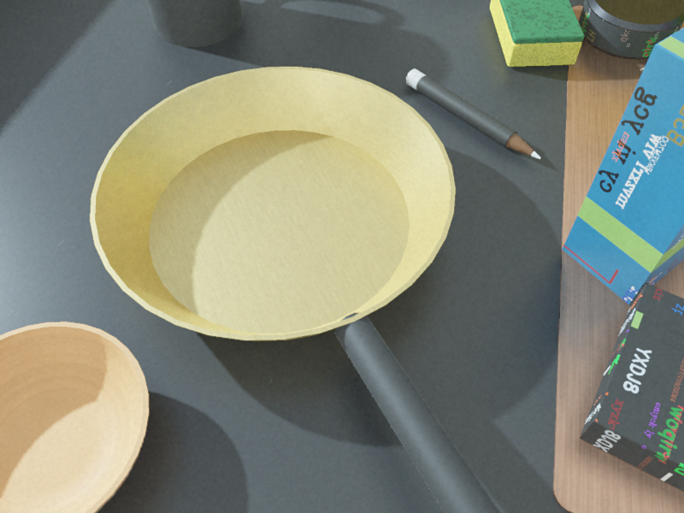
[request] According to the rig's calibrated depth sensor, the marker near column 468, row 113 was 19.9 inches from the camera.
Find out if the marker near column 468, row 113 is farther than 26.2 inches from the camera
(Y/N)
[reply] N
